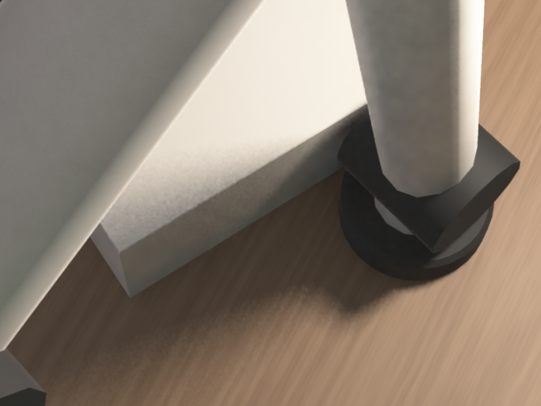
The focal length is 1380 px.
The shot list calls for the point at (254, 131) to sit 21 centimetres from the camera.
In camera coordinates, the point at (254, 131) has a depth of 94 centimetres.
